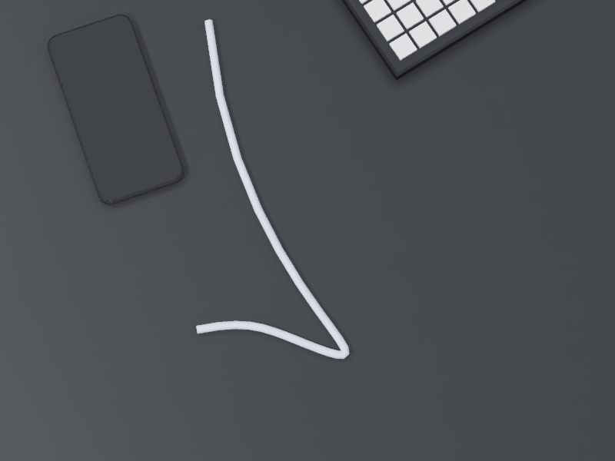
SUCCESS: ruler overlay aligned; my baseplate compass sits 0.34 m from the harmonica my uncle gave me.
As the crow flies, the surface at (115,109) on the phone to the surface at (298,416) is 0.29 m.
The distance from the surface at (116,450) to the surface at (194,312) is 0.13 m.
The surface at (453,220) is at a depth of 1.95 m.
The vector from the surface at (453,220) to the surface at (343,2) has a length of 0.2 m.
